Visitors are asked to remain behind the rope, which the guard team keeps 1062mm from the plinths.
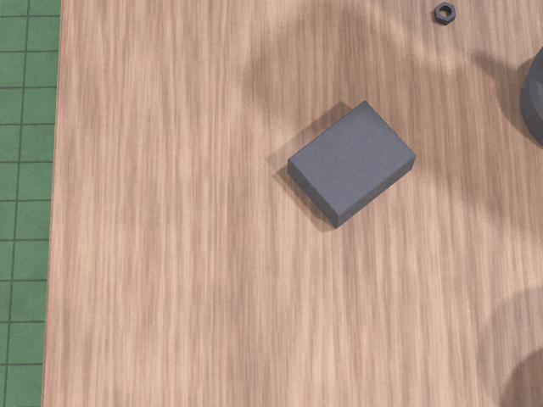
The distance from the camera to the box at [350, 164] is 692mm.
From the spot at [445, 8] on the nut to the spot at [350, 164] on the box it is 139mm.
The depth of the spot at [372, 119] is 701mm.
